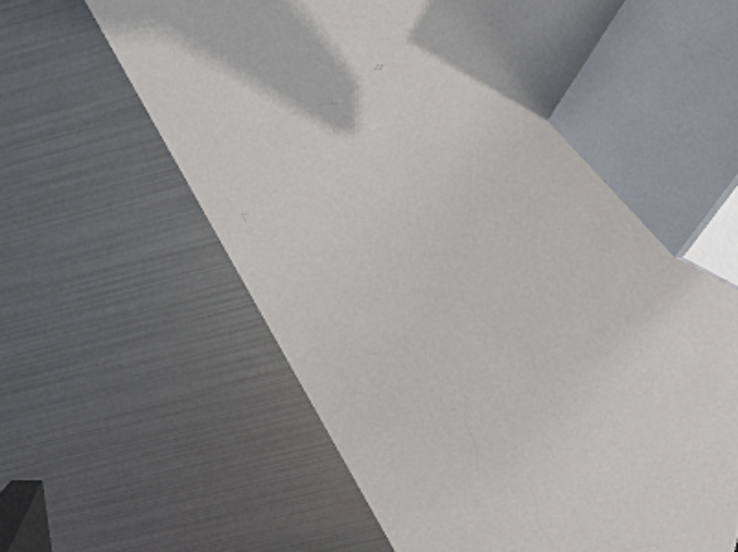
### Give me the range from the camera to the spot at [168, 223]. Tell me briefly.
Approximately 190 mm.

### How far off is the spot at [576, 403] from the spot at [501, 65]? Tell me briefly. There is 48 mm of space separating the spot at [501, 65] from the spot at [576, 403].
It comes to 48 mm.

